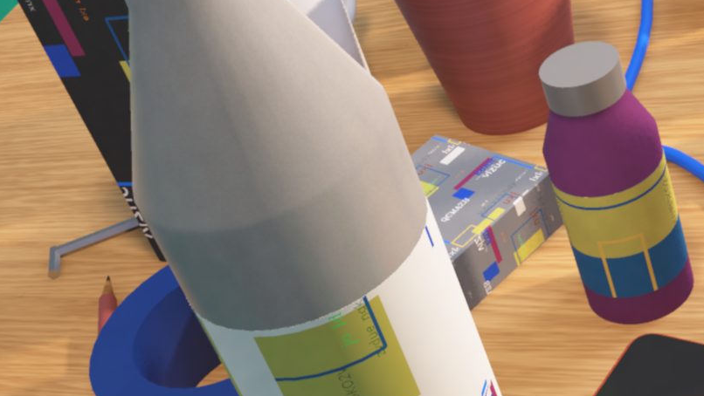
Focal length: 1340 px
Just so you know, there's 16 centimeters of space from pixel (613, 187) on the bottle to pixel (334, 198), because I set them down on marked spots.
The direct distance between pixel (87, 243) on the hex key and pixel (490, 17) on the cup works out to 22.1 centimeters.
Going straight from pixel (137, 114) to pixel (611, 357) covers 21.9 centimeters.
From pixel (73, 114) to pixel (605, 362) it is 39.4 centimeters.
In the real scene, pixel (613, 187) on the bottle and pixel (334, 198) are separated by 16 centimeters, point to point.
